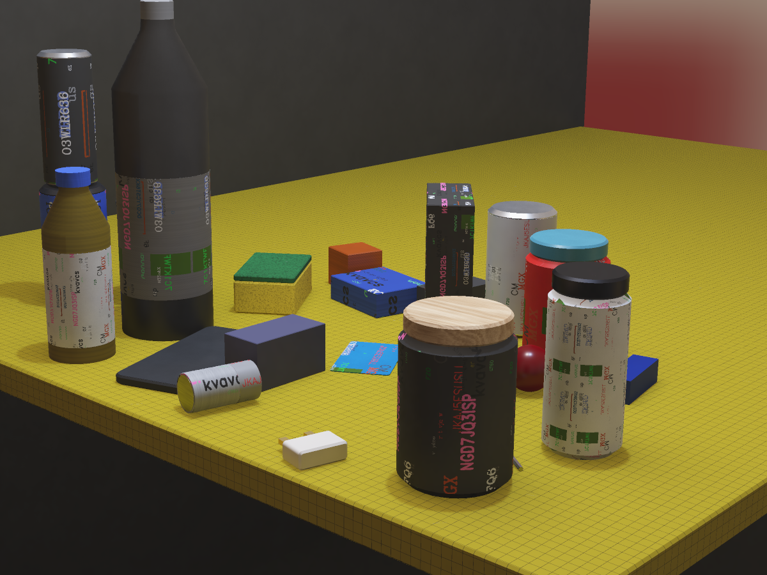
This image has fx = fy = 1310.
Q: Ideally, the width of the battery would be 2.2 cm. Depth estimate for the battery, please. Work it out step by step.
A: Actual size ≈ 3.2 cm
Edge pixels: (215, 367), (223, 406)
Size in the image = √((223 - 215)² + (406 - 367)²) = 40 px
Depth = focal length · actual size / size in the image = 1310 · 3.2 / 40 = 104.8 cm
